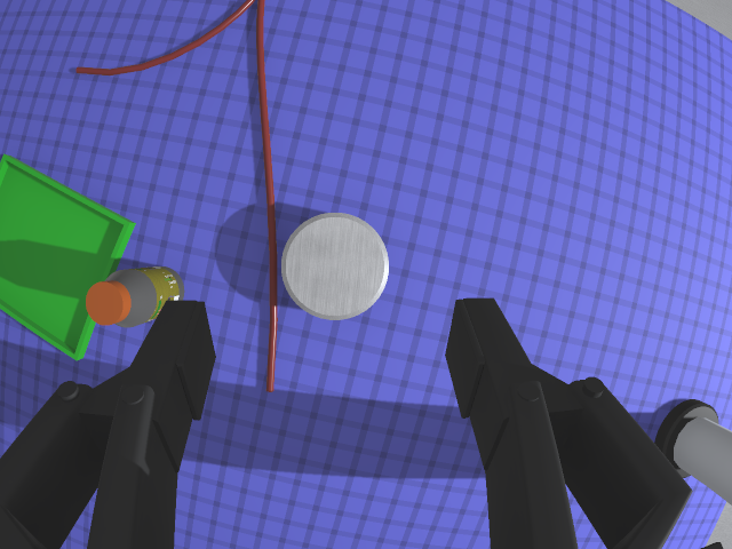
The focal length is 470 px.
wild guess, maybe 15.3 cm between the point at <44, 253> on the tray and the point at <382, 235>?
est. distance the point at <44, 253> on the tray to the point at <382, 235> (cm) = 32.5
